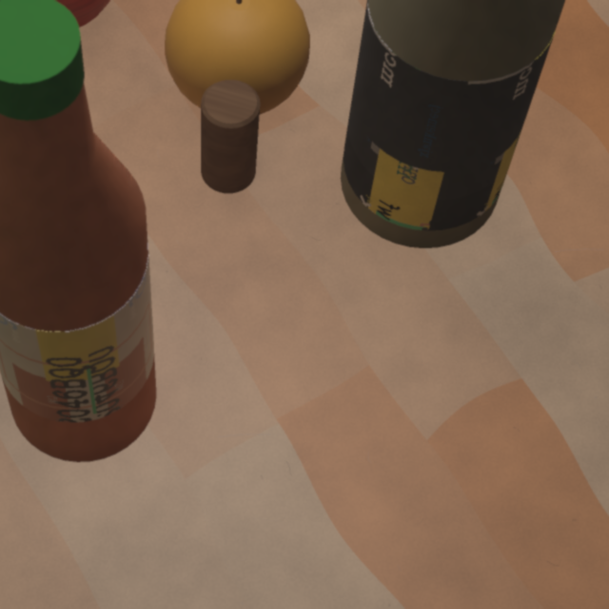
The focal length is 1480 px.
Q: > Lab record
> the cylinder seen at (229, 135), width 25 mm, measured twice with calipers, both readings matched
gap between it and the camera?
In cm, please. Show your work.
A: Actual size = 2.5 cm (given)
Opposite edges: (201, 137), (257, 137)
Size in pixels = 257 - 201 = 56 px
Distance = focal length × actual size / size in pixels = 1480 × 2.5 / 56 = 66.1 cm
